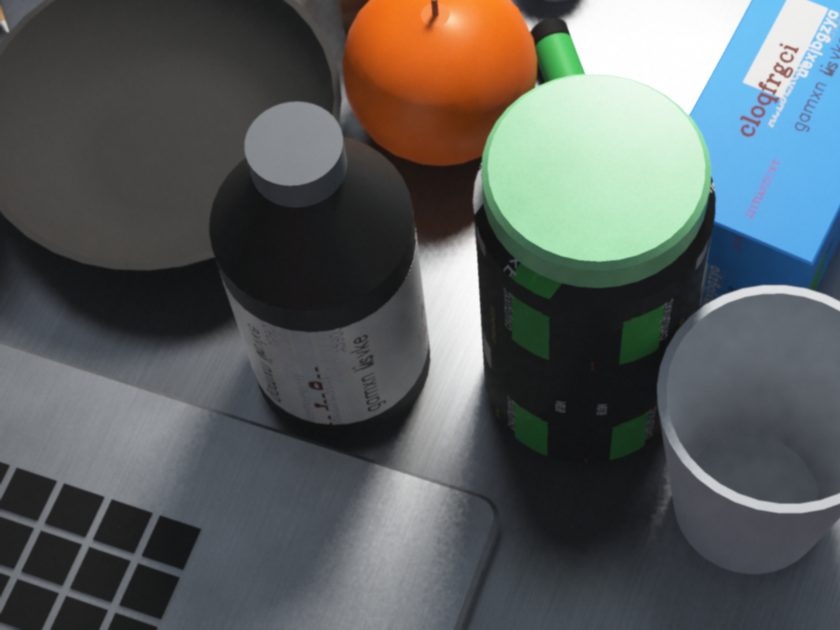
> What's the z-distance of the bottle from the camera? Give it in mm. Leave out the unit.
555
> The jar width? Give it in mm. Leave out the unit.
74
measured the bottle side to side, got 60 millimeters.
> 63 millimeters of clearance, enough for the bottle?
Yes
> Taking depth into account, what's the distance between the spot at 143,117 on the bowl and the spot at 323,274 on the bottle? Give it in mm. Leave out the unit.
181
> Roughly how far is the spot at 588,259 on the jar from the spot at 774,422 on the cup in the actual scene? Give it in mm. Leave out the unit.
141
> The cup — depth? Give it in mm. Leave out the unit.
587
